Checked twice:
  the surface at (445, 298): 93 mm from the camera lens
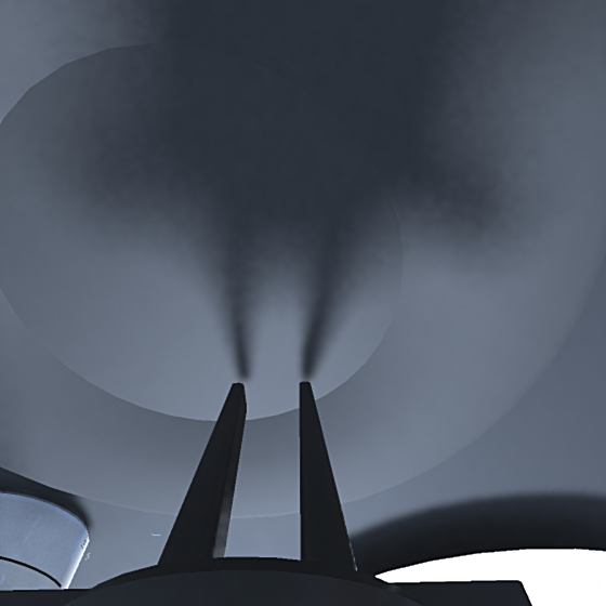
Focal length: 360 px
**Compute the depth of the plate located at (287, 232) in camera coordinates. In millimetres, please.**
Approx. 87 mm

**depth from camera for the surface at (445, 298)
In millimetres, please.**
93 mm

